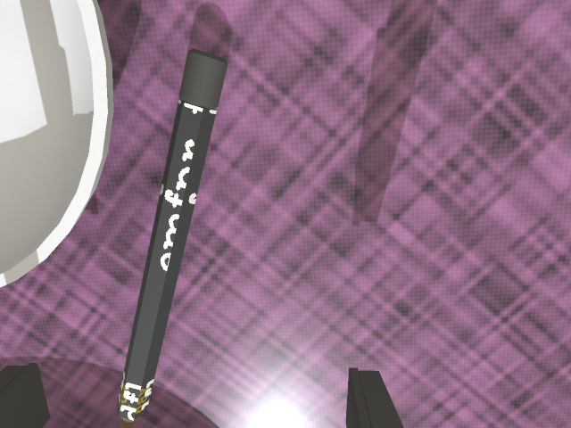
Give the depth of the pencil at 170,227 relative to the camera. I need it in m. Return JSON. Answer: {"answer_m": 0.111}
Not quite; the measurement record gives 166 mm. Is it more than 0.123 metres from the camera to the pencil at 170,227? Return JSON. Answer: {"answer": true}
